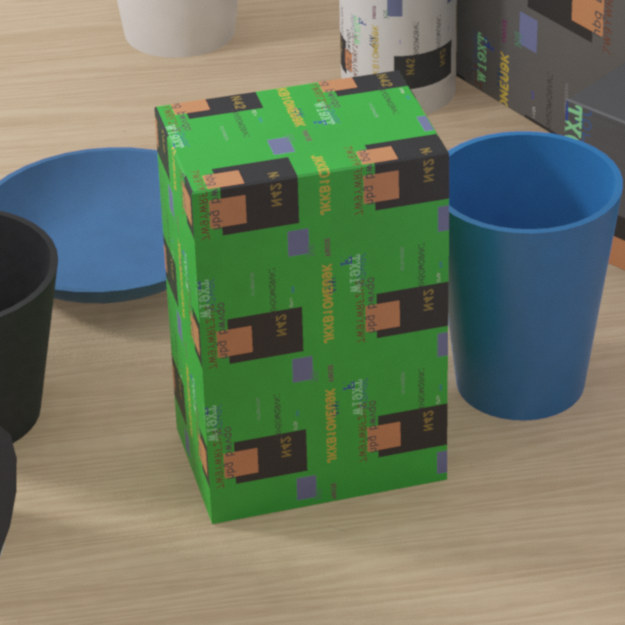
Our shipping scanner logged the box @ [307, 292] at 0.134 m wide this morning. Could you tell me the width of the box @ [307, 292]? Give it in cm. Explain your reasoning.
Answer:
Real size: about 13.4 cm (your figure)
So the width is 13.4 cm.
